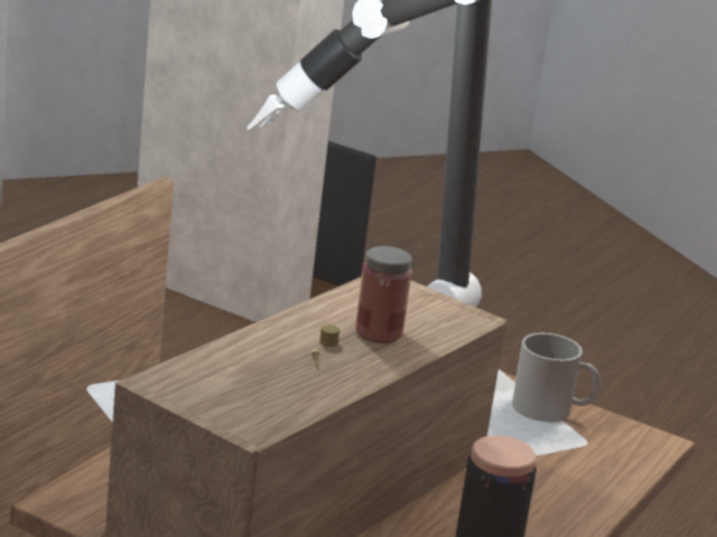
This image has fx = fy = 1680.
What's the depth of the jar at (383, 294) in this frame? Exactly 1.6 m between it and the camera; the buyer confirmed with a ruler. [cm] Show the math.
Distance from the camera ~ 160.0 cm (from the question)
So the depth is 160.0 cm.
